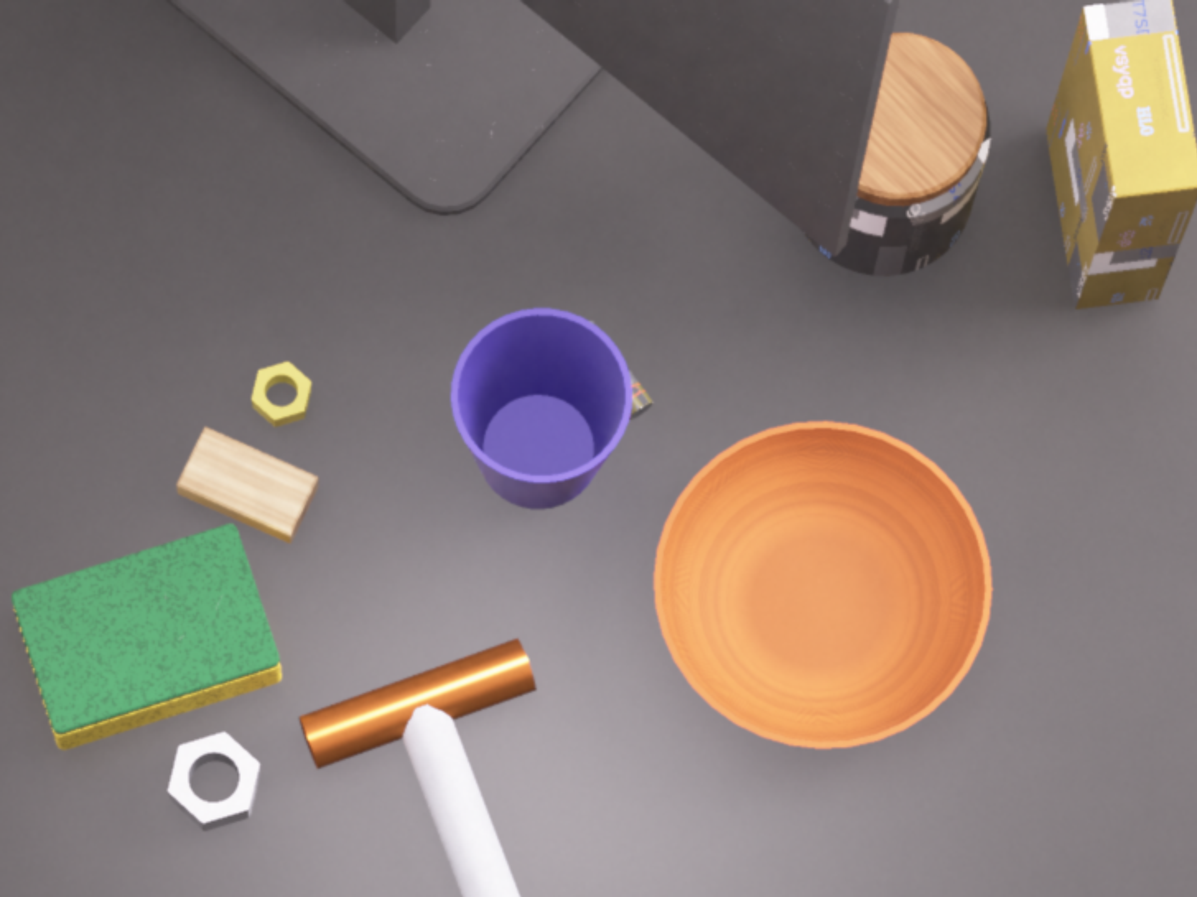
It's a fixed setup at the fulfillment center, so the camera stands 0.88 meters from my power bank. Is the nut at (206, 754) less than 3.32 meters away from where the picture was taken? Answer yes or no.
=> Yes.
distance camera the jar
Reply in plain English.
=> I'd estimate 2.76 meters.
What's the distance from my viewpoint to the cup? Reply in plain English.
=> Somewhere near 2.85 meters.
